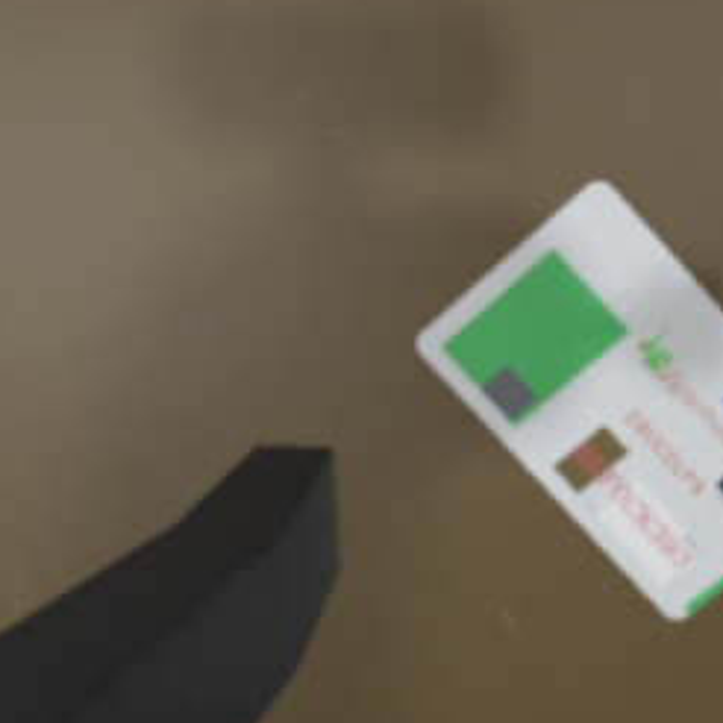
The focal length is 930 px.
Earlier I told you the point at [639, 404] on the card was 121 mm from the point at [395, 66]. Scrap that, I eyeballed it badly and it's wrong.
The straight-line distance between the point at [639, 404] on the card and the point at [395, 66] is 87 mm.
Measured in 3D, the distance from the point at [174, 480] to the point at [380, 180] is 84 mm.
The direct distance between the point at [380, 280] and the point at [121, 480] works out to 77 mm.
